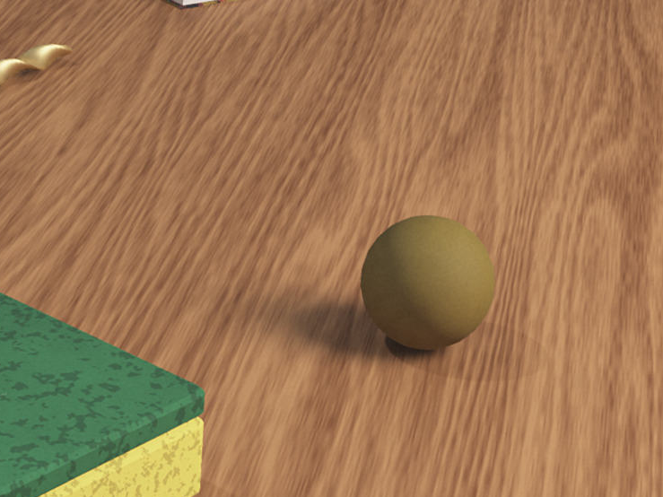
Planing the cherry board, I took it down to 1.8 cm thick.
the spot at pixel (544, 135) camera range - 62 cm
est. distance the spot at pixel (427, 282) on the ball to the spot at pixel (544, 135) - 17.1 cm
